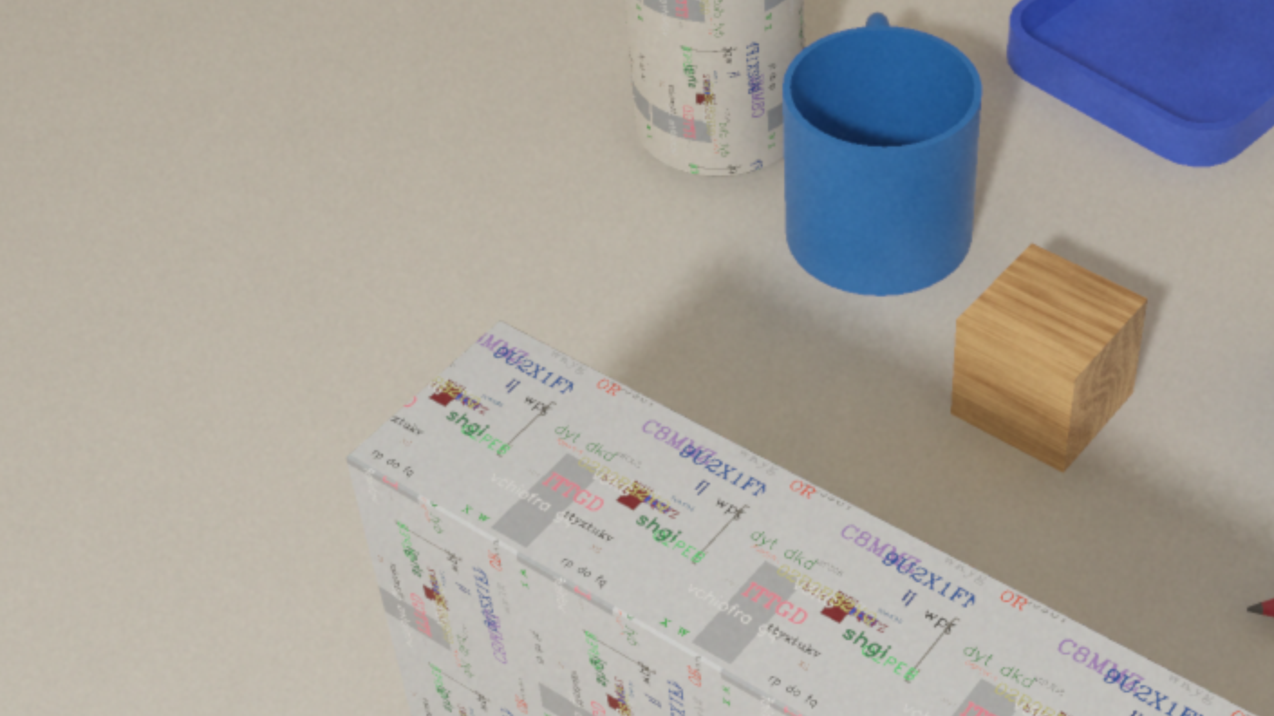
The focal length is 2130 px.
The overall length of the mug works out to 115 mm.
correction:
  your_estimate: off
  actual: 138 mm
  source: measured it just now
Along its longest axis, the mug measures 138 mm.
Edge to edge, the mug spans 90 mm.
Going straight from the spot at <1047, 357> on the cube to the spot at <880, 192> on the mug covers 125 mm.
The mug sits 1000 mm from the camera.
